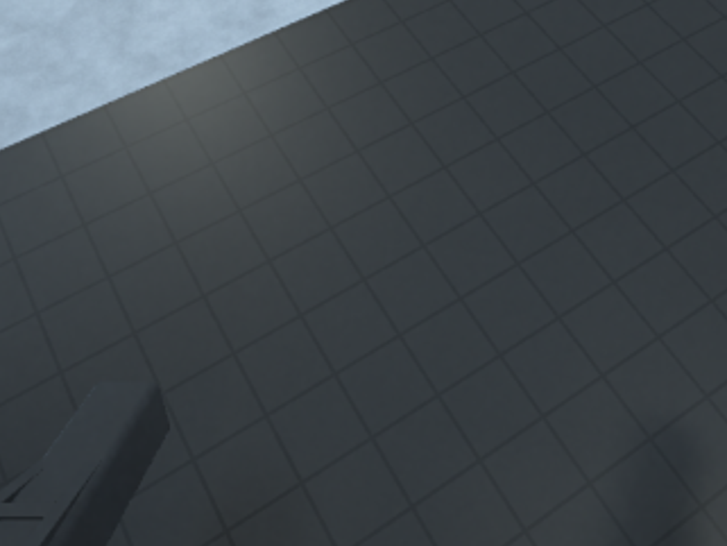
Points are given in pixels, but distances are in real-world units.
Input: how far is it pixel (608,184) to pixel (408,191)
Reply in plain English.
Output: The segment joining pixel (608,184) and pixel (408,191) has a length of 48 millimetres.
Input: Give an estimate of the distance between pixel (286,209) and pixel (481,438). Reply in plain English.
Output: The straight-line distance between pixel (286,209) and pixel (481,438) is 69 millimetres.
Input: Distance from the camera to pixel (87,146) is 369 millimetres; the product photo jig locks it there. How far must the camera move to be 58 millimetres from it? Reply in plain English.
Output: It works out to 311 millimetres.
